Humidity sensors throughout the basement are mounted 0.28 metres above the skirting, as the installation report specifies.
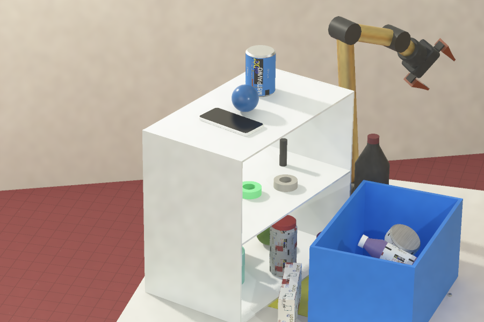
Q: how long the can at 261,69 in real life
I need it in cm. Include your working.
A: Distance from the camera ≈ 505.0 cm
Edge pixels: (260, 45), (260, 96)
Size in pixels = 96 - 45 = 51 px
Focal length ≈ 2060 px
True size = distance from the camera * size in pixels / focal length = 505.0 * 51 / 2060 = 12.5 cm
